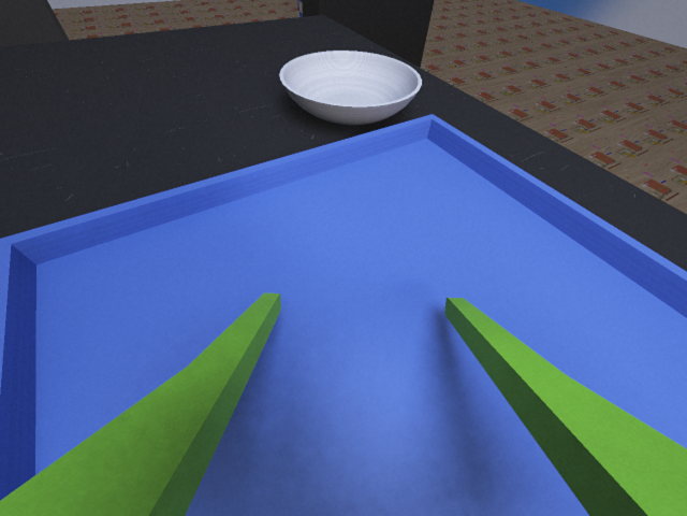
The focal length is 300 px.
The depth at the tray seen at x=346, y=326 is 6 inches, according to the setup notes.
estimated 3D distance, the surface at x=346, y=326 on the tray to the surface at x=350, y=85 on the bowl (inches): 11
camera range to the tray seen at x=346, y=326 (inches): 6
